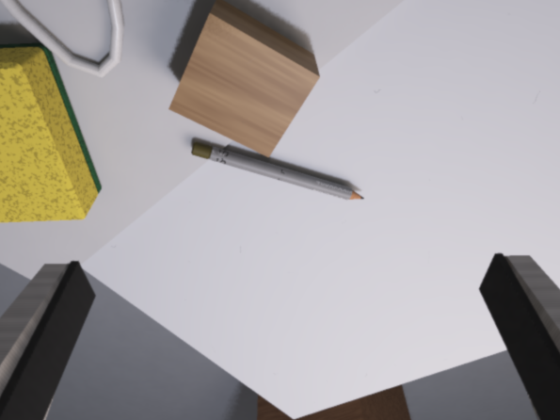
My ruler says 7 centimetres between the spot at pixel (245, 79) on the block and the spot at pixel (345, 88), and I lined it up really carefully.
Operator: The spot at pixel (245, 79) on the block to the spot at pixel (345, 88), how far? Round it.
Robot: 7 centimetres
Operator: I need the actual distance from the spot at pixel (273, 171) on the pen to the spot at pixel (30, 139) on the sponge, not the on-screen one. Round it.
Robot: approximately 14 centimetres
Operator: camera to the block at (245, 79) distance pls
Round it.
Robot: approximately 20 centimetres
